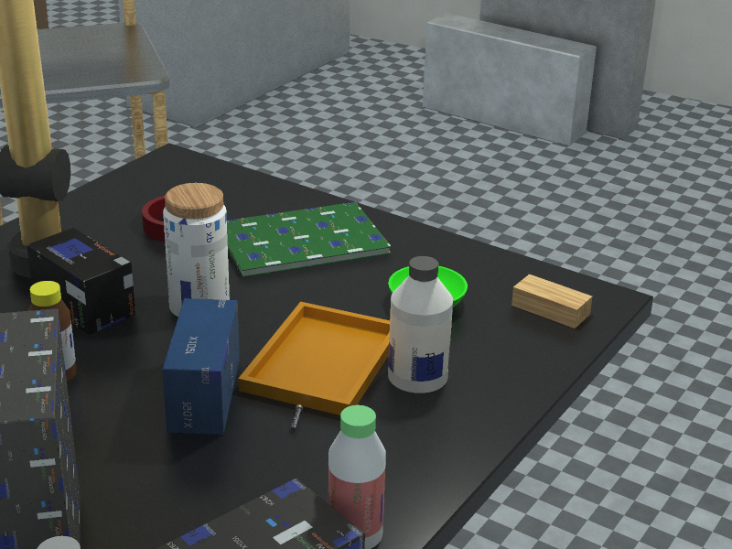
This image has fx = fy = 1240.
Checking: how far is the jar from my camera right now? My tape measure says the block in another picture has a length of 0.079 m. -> 1.36 m
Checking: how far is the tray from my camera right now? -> 1.35 m
